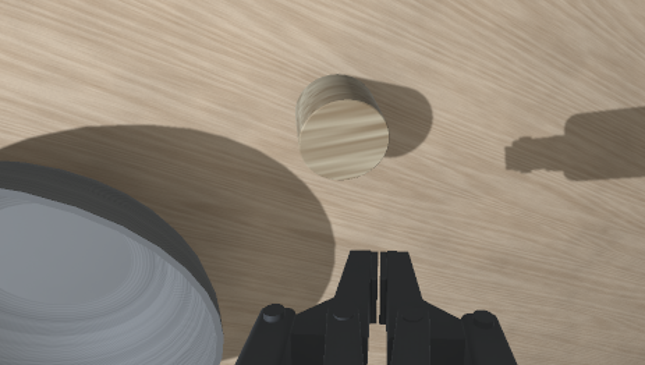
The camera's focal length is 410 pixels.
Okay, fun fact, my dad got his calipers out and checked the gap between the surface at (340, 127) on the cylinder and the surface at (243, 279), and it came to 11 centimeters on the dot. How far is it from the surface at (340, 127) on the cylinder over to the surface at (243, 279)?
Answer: Straight line: 11 centimeters.
